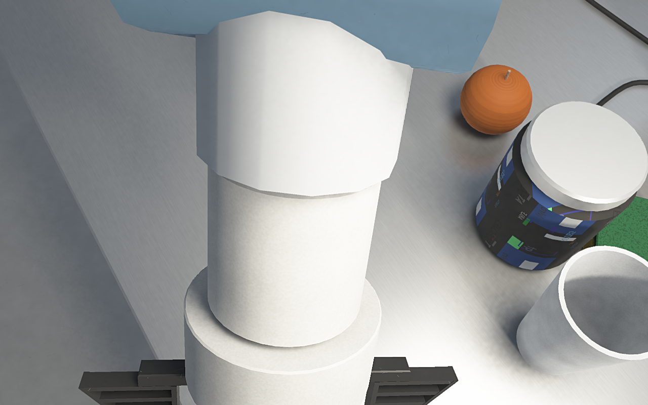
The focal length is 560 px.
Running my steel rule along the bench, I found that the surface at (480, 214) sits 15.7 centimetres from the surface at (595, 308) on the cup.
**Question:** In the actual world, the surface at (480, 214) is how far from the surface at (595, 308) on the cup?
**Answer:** 15.7 centimetres

